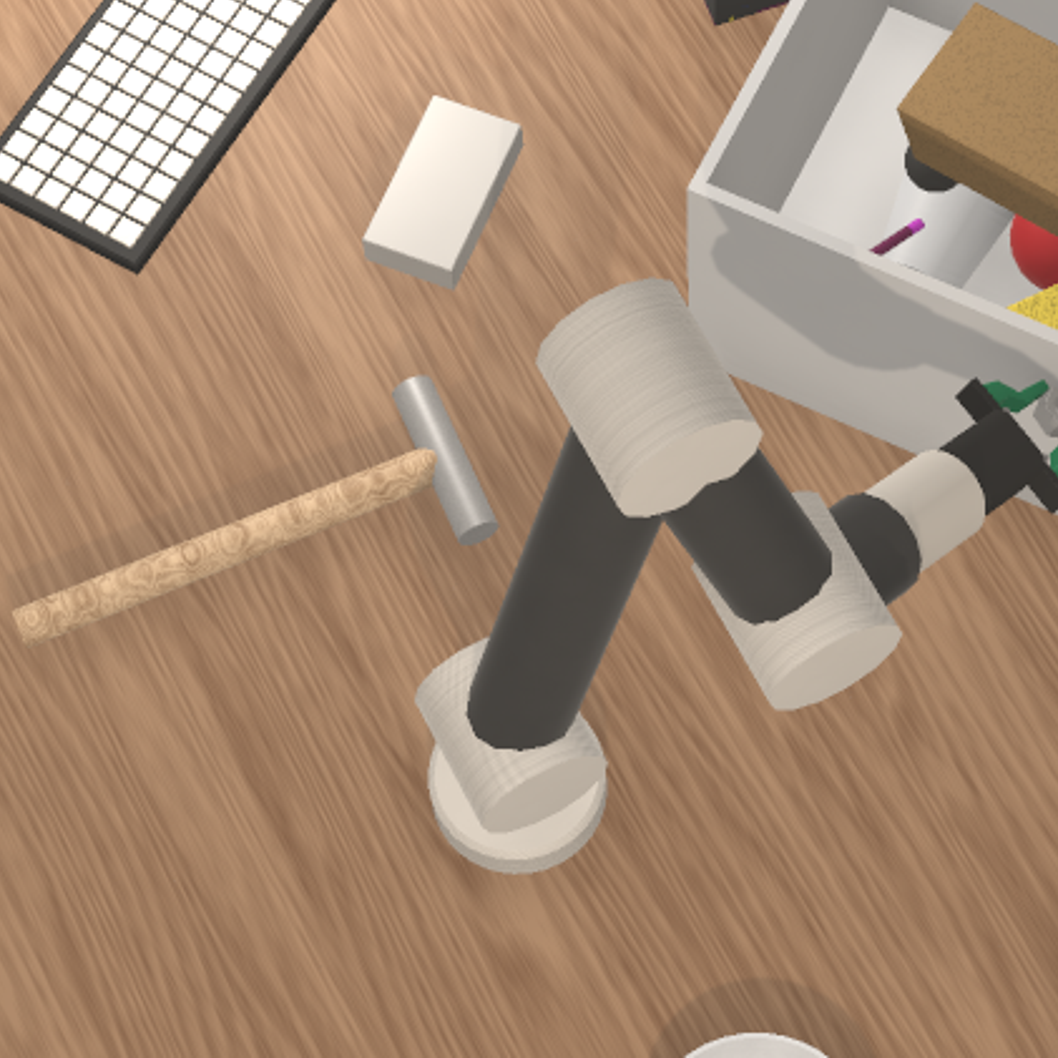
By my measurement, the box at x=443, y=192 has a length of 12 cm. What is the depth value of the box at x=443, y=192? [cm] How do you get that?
True span = 12.0 cm, as given
Edges: (404, 272), (481, 111)
Apparent span = √((481 - 404)² + (272 - 111)²) = 178 px
Focal length ≈ 3550 px
Distance = focal length × true span / apparent span = 3550 × 12.0 / 178 = 239.3 cm
